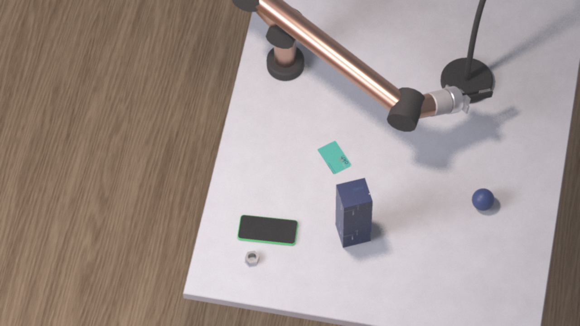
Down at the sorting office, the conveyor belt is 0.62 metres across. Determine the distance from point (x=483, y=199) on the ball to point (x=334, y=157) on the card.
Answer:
A straight line from point (x=483, y=199) on the ball to point (x=334, y=157) on the card would be 0.4 metres long.
